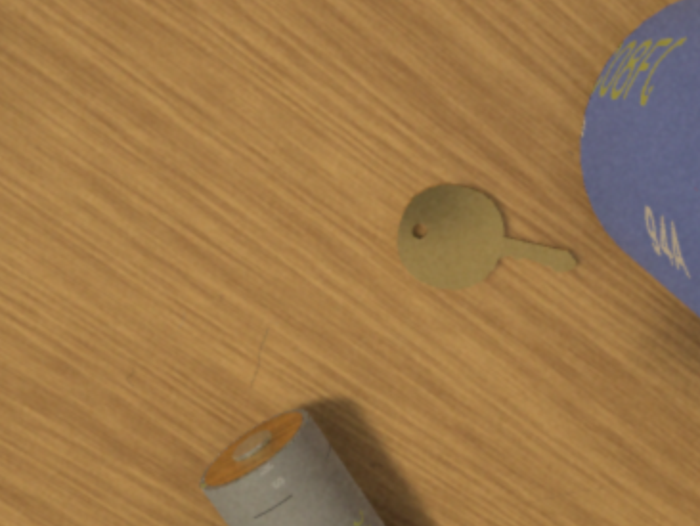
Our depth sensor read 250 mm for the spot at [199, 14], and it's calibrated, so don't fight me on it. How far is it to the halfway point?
125 mm
